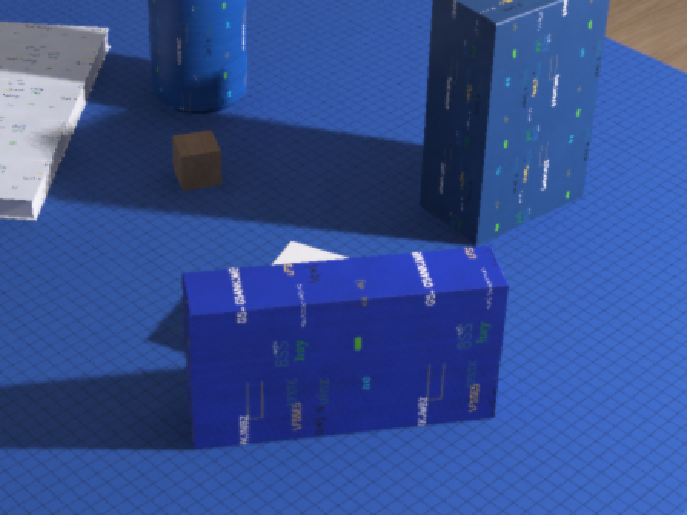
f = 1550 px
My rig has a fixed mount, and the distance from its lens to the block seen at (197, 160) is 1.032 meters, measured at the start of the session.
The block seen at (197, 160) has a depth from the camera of 1.032 meters.
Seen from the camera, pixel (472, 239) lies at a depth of 0.999 meters.
